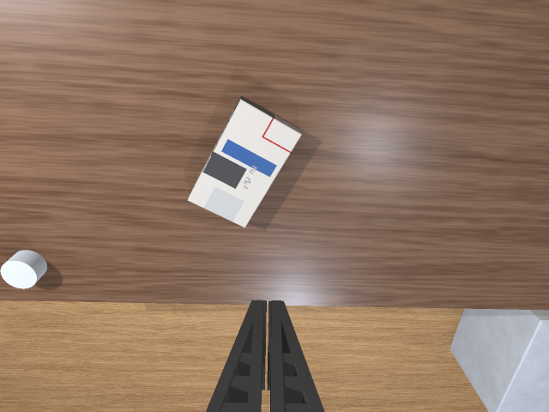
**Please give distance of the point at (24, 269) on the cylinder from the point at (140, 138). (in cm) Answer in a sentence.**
Going straight from the point at (24, 269) on the cylinder to the point at (140, 138) covers 20.6 cm.

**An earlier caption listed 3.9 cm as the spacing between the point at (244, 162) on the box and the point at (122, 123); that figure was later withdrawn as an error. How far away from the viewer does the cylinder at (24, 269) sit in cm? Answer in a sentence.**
The z-distance from the camera to the cylinder at (24, 269) is 40.6 cm.

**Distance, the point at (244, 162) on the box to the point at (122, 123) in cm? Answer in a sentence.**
Taking depth into account, the point at (244, 162) on the box and the point at (122, 123) are 13.1 cm apart.

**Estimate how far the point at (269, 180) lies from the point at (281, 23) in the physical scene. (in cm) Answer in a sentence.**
Taking depth into account, the point at (281, 23) and the point at (269, 180) are 15 cm apart.

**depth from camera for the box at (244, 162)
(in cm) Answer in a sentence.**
The distance between the lens and the box at (244, 162) is 36.4 cm.

